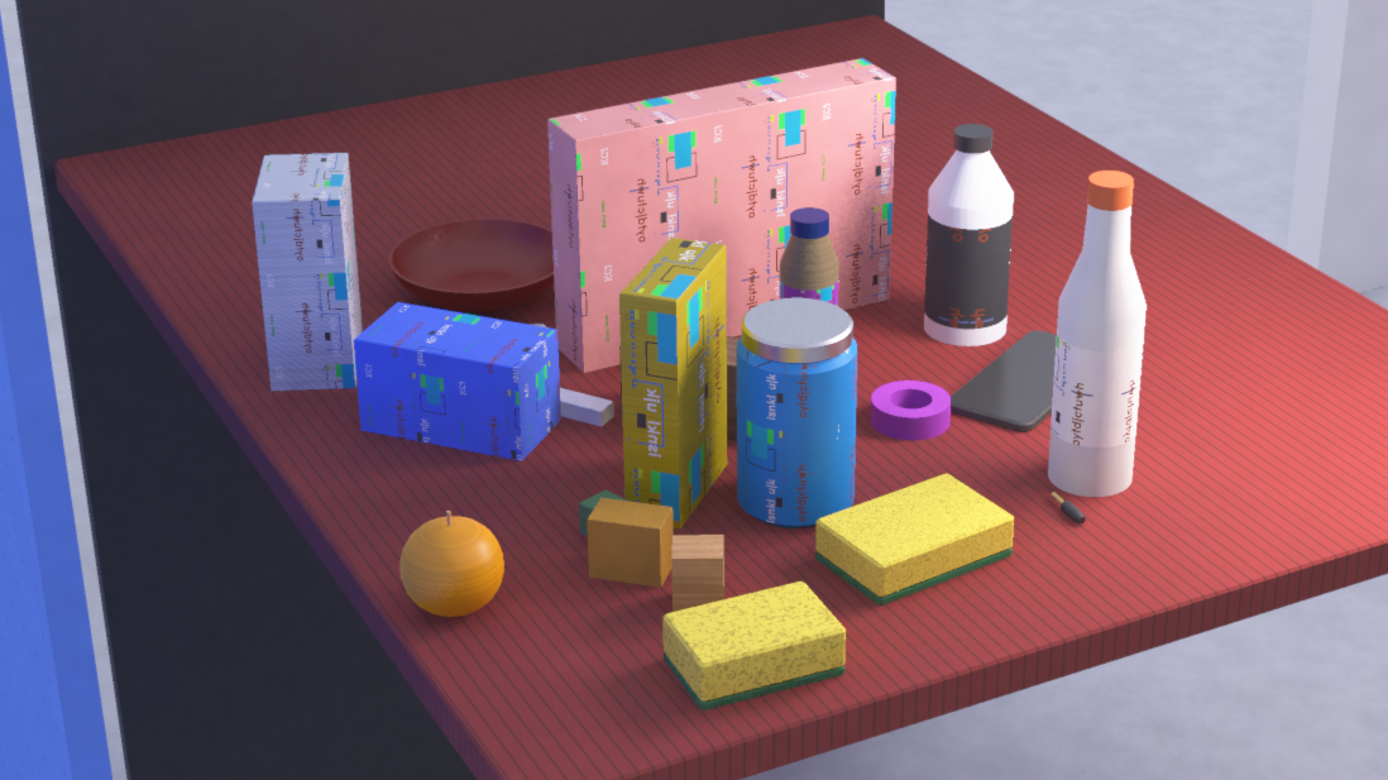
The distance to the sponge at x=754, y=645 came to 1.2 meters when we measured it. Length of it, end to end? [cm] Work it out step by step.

Depth ~ 120.0 cm, as given
Edge pixels: (669, 666), (840, 623)
Size in pixels = sqrt((840 - 669)**2 + (666 - 623)**2) = 176 px
Focal length ~ 2470 px
True size = depth * size in pixels / focal length = 120.0 * 176 / 2470 = 8.6 cm
